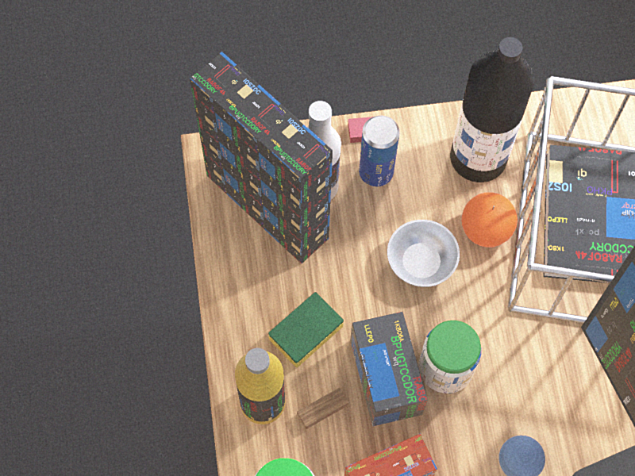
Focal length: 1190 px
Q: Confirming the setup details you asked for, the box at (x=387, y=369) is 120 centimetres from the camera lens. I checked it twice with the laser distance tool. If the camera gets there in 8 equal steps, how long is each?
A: 15 centimetres.
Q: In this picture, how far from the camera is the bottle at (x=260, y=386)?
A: 113 centimetres.
